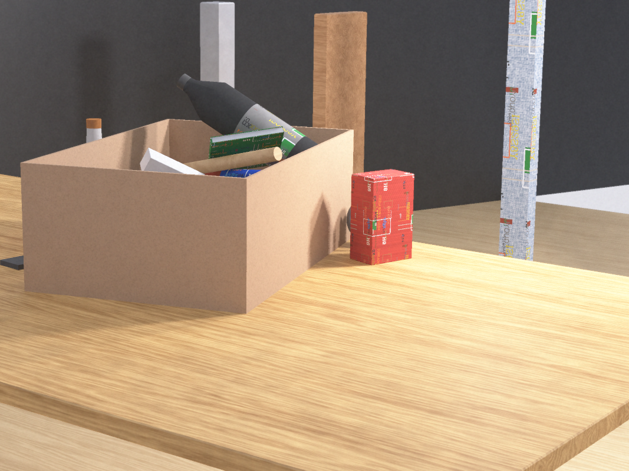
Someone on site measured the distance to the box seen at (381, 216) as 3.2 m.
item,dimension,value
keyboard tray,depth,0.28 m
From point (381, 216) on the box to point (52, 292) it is 0.8 m.
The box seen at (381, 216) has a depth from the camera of 3.2 m.
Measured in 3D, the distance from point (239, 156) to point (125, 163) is 0.4 m.
